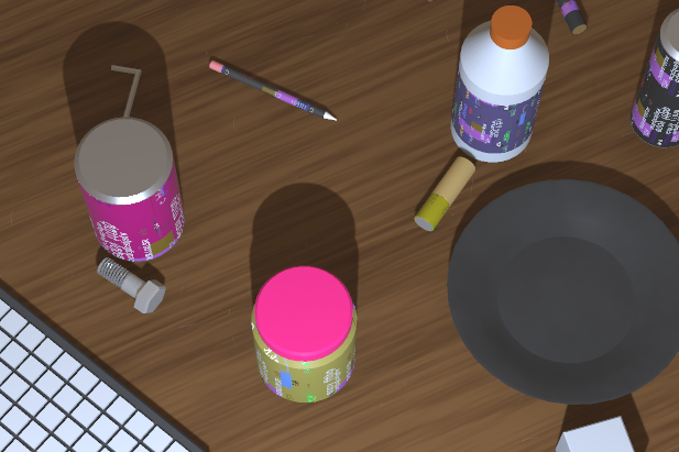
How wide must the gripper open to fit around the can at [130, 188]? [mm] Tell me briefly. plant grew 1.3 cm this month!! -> Maybe 71 mm.
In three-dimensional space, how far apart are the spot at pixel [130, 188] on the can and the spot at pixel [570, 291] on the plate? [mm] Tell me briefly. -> Roughly 356 mm in a straight line.
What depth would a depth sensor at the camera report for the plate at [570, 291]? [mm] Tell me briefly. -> Around 1235 mm.
